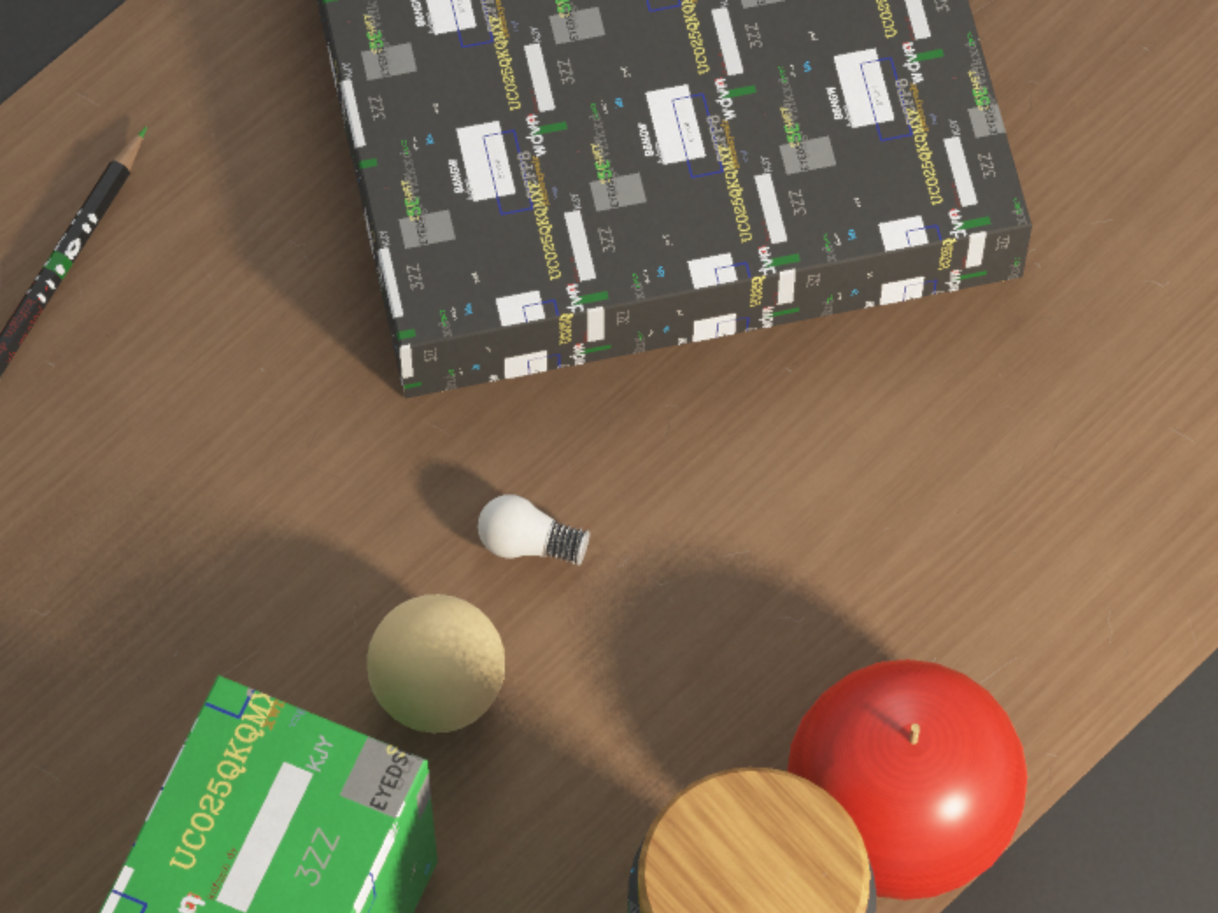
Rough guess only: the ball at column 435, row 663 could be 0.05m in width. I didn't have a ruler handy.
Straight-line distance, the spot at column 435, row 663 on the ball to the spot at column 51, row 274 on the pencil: 0.2m.
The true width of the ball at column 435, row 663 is 0.04m.
